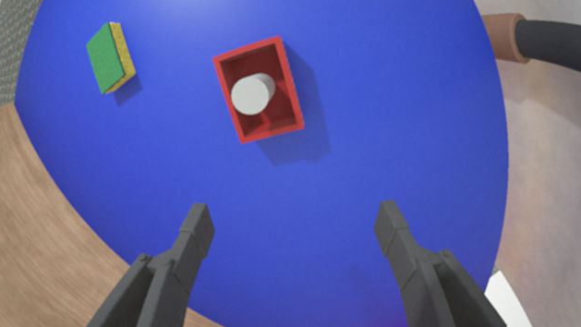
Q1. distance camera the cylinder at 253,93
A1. Approximately 0.179 m.

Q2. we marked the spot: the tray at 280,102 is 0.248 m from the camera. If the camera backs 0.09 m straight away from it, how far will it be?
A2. 0.338 m.

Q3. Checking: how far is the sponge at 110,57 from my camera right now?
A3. Approximately 0.19 m.

